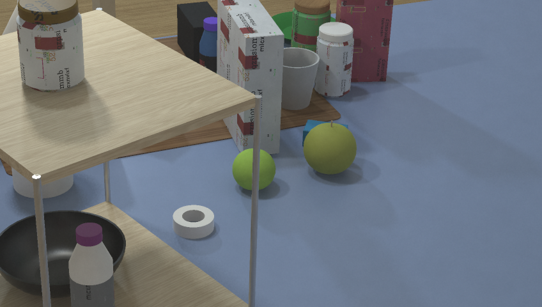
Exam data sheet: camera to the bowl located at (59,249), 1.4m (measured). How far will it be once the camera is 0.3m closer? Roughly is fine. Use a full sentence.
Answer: That would be 1.1m.
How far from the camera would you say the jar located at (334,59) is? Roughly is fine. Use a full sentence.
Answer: The depth of the jar located at (334,59) is 1.8m.
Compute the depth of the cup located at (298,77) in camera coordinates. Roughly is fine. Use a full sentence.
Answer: Seen from the camera, the cup located at (298,77) lies at a depth of 1.8m.
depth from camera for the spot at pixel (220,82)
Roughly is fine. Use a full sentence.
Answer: The z-distance from the camera to the spot at pixel (220,82) is 1.2m.
